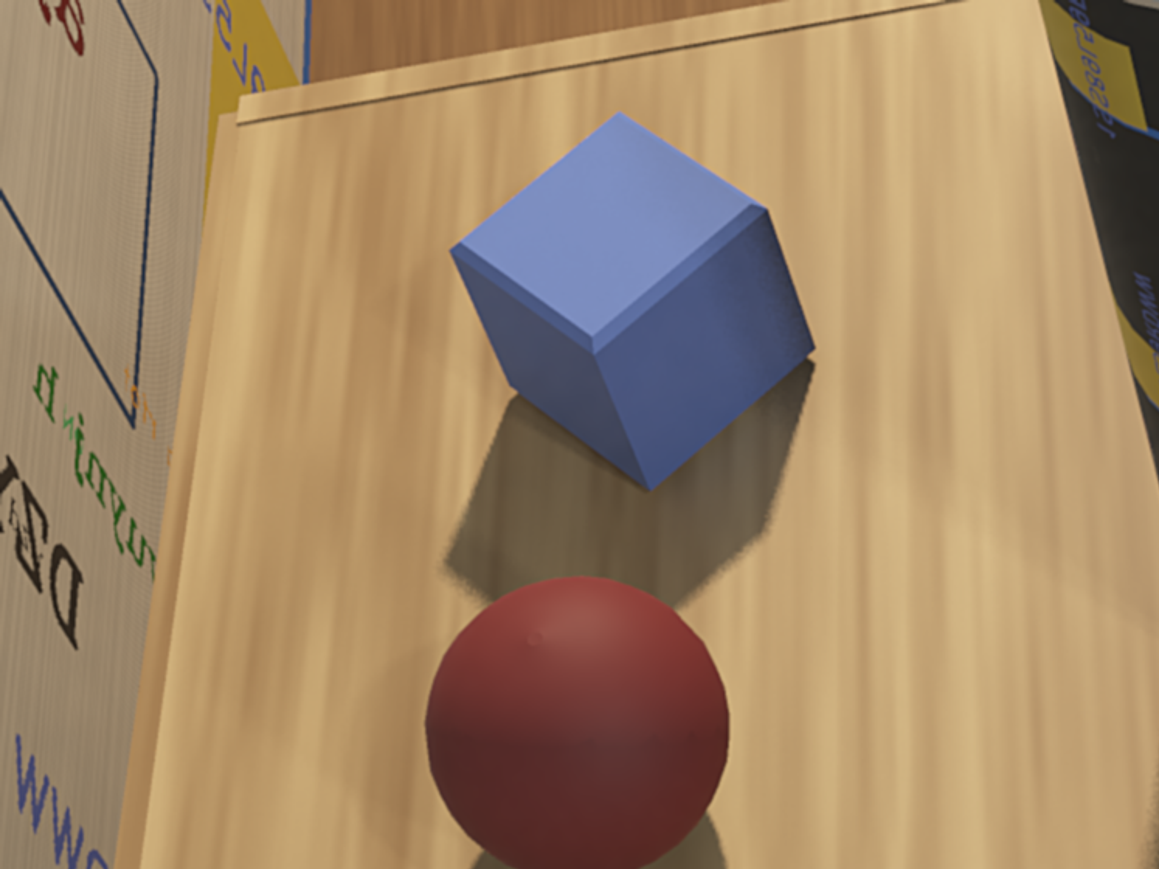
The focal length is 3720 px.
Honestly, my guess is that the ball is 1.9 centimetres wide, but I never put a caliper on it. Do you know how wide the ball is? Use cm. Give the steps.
Depth ≈ 47.8 cm
Edge pixels: (469, 837), (684, 622)
Apparent span = √((684 − 469)² + (837 − 622)²) = 304 px
Physical span = depth × apparent span / focal length = 47.8 × 304 / 3720 = 3.9 cm
